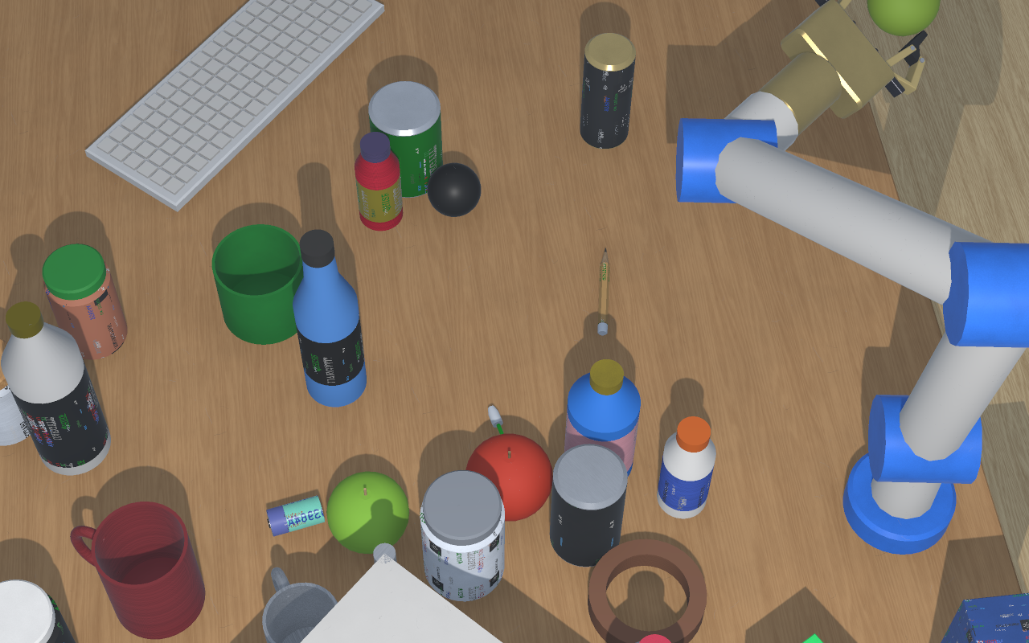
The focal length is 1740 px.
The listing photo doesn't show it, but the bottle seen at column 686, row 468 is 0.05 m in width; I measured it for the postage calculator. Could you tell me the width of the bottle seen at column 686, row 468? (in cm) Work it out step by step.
Actual span = 5.0 cm (given)
Answer: 5.0 cm
